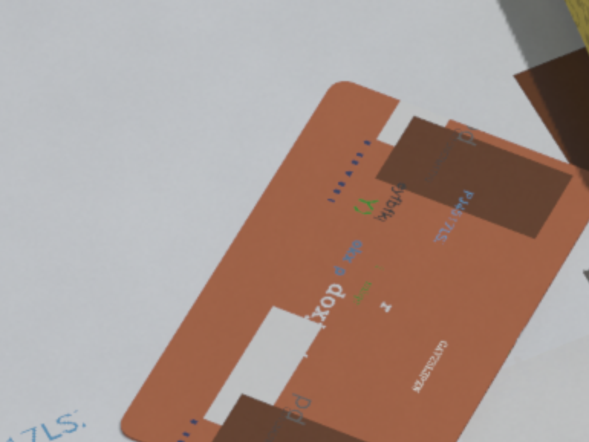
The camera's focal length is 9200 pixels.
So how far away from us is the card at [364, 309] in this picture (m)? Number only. 1.6
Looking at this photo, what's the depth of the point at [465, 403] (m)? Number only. 1.58
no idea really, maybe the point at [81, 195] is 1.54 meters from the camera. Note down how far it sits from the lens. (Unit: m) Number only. 1.61
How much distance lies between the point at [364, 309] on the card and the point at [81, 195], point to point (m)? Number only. 0.06
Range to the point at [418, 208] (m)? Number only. 1.61
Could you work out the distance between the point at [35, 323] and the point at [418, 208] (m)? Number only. 0.07
